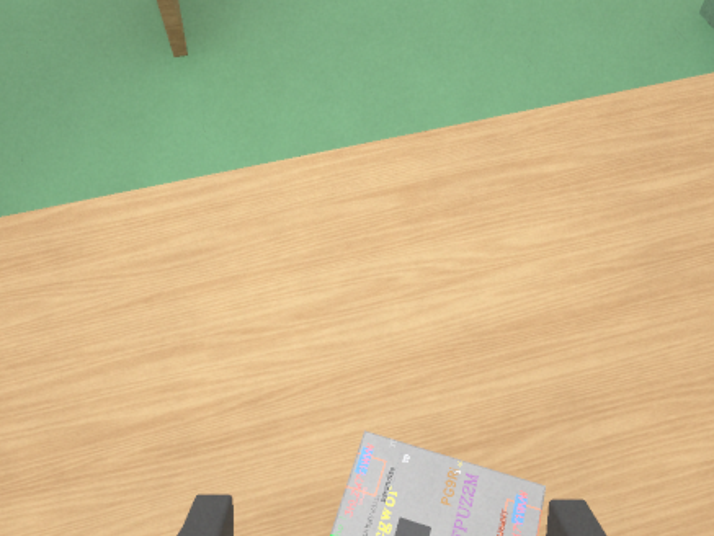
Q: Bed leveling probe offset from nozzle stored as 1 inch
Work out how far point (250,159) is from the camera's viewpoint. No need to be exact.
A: Somewhere near 53 inches.
